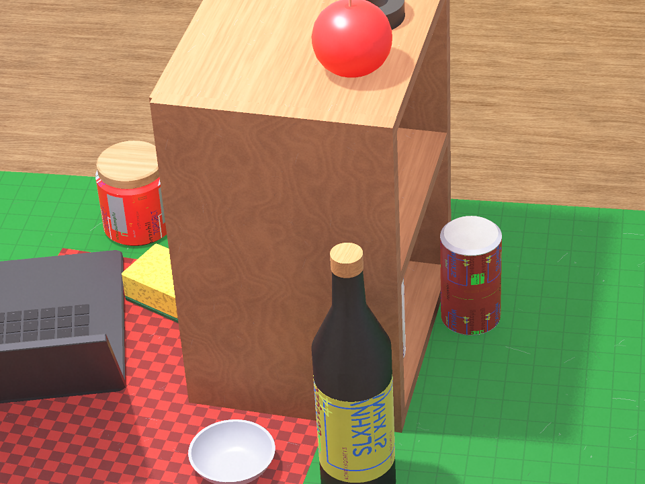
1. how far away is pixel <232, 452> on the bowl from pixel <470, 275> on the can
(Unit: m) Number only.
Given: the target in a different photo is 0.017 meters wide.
0.32
